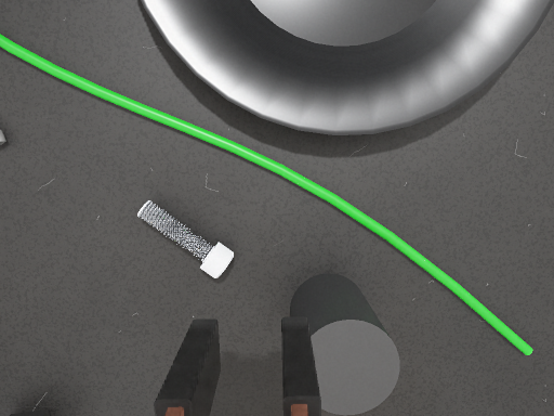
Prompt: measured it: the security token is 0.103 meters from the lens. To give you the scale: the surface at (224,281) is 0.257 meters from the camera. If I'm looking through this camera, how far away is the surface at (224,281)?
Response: 0.257 meters.

